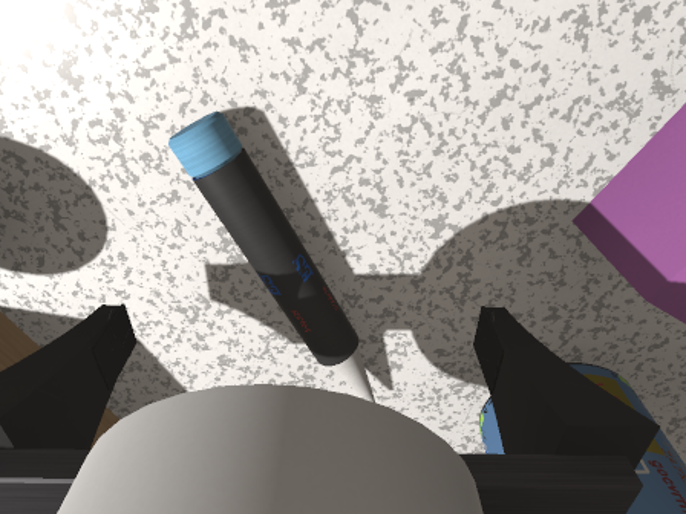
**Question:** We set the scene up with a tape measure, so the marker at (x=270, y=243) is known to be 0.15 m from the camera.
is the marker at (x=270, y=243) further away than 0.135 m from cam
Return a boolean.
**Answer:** True

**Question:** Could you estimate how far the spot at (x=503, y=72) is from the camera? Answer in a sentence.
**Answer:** The camera is 0.139 m from the spot at (x=503, y=72).

